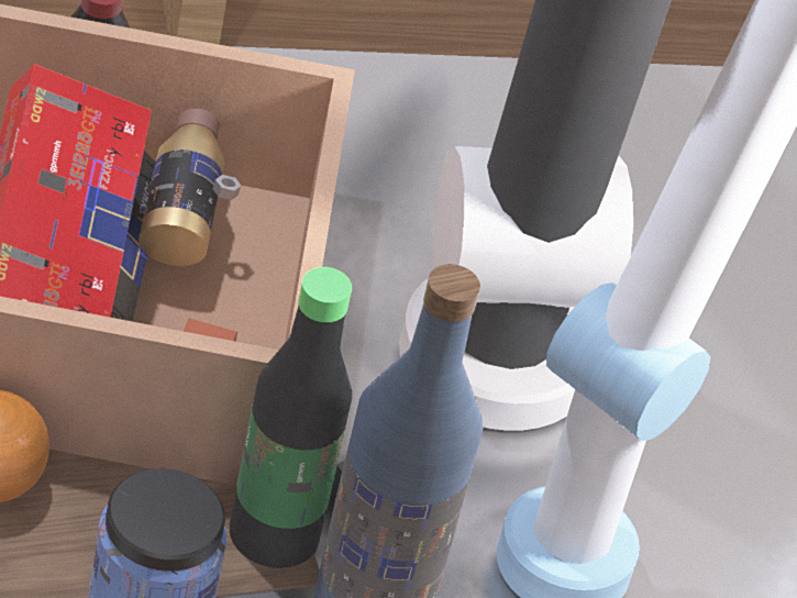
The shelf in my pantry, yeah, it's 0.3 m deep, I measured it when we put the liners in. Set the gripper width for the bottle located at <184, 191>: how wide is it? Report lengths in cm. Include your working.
Distance from the camera ≈ 207.2 cm
Edge pixels: (152, 180), (216, 193)
Span in pixels = √((216 − 152)² + (193 − 180)²) = 65 px
Focal length ≈ 2980 px
Real span = distance from the camera × span in pixels / focal length = 207.2 × 65 / 2980 = 4.5 cm
